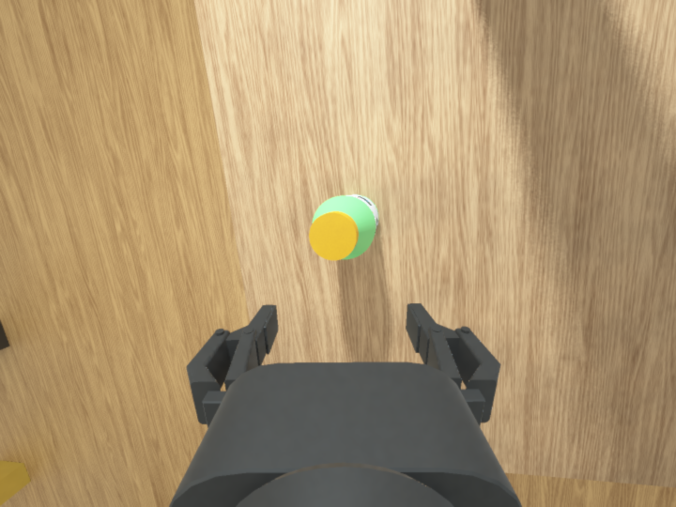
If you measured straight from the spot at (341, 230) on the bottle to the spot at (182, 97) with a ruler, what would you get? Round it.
46 inches
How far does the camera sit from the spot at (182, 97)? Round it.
40 inches
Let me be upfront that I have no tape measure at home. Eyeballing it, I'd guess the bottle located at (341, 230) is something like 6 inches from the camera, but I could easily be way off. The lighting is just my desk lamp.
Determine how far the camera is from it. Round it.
7 inches
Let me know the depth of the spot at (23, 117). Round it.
45 inches
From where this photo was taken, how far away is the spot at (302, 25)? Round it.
11 inches
